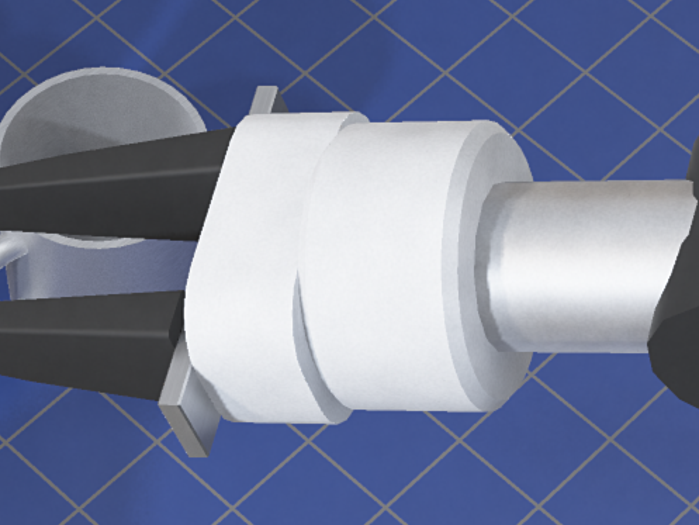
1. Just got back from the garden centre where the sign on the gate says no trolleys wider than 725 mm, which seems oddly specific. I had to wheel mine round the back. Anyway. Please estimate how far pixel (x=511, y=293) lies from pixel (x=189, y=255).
around 345 mm
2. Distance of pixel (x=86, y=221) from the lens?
around 805 mm
